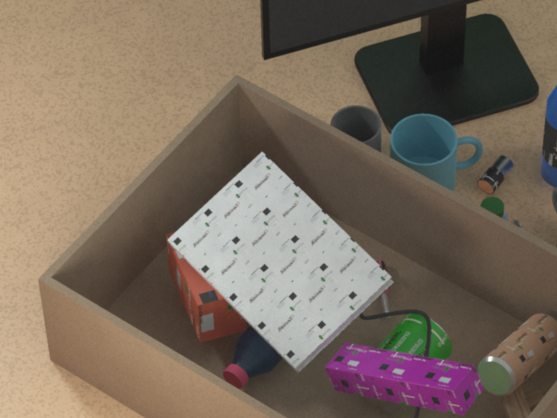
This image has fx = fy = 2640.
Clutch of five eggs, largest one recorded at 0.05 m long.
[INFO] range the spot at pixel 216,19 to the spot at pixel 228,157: 0.29 m
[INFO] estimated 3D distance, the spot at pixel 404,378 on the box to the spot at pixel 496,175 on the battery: 0.45 m
